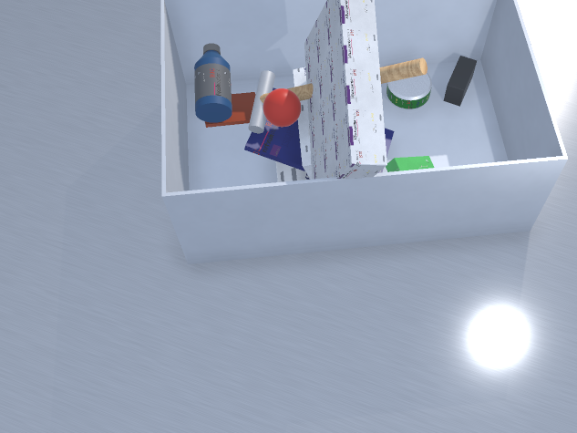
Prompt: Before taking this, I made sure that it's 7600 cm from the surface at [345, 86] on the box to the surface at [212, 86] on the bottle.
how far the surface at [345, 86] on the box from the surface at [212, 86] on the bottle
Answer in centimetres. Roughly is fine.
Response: About 30 cm, going by the photo. Is 7600 cm a typo?

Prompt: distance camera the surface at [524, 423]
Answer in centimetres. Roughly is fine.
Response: 107 cm

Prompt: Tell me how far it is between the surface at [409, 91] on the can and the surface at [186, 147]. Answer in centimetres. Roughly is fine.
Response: 43 cm

